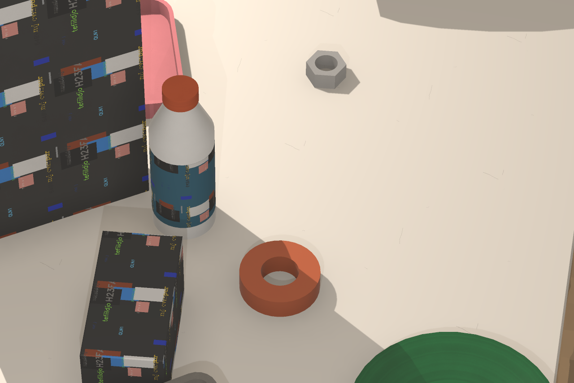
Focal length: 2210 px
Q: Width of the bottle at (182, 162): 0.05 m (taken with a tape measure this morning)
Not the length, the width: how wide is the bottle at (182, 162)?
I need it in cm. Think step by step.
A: True size = 5.0 cm (from the question)
There's nothing to calculate: the width is 5.0 cm.
